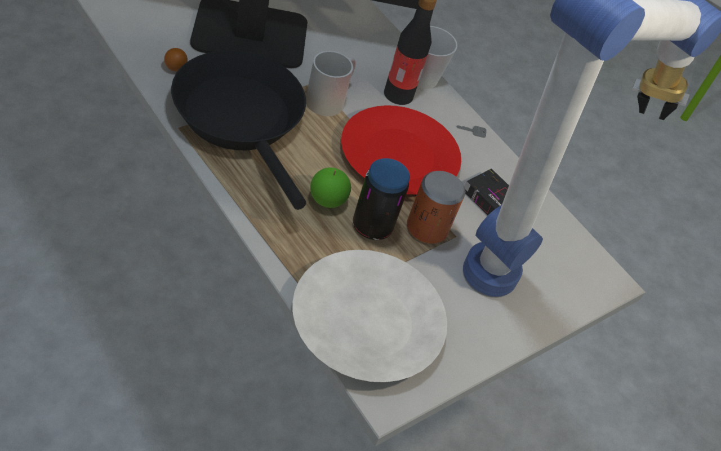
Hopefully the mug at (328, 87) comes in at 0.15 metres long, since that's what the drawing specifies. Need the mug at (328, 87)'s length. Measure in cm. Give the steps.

Distance from the camera ≈ 162.7 cm
Edge pixels: (319, 114), (337, 51)
Size in pixels = √((337 - 319)² + (114 - 51)²) = 66 px
Focal length ≈ 880 px
True size = distance from the camera × size in pixels / focal length = 162.7 × 66 / 880 = 12.2 cm
